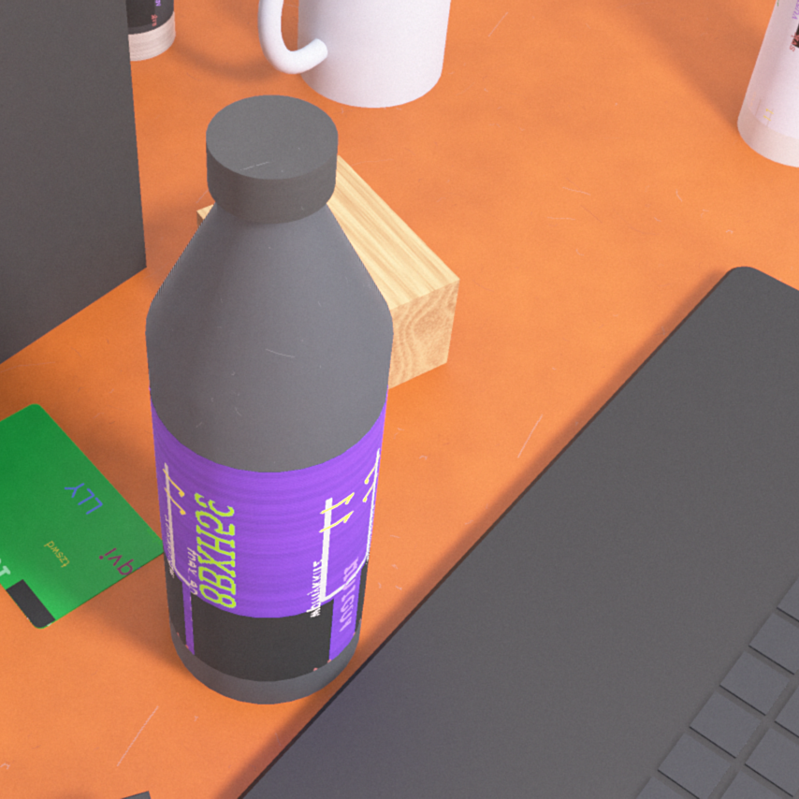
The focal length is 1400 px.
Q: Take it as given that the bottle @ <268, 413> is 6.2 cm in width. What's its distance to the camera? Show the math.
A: Actual size ≈ 6.2 cm (as stated)
Edge pixels: (149, 387), (384, 411)
Size in pixels = √((384 − 149)² + (411 − 387)²) = 236 px
Distance = focal length × actual size / size in pixels = 1400 × 6.2 / 236 = 36.8 cm
